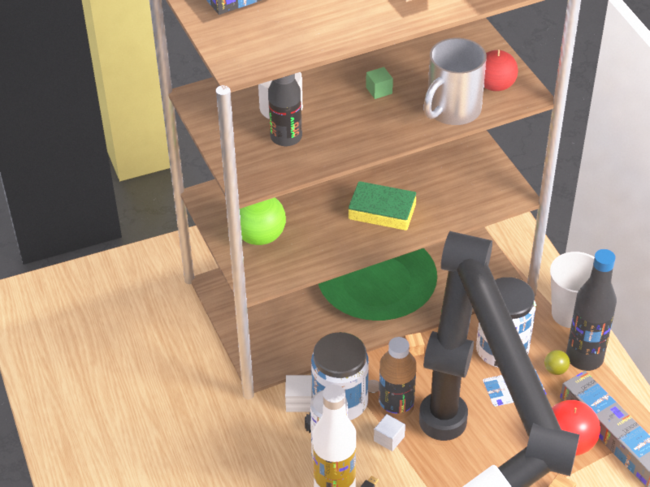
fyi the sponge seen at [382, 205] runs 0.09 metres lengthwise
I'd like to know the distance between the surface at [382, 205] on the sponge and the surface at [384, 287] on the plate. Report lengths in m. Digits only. 0.22
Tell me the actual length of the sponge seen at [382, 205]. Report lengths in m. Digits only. 0.09
